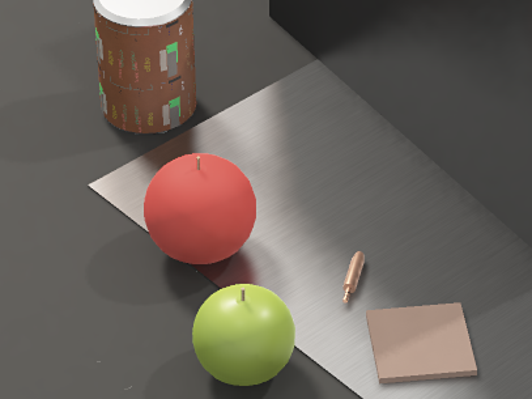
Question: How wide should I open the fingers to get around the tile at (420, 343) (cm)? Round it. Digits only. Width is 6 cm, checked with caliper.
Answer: 6

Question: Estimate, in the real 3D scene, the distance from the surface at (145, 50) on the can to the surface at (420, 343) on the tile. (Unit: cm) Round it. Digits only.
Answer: 29

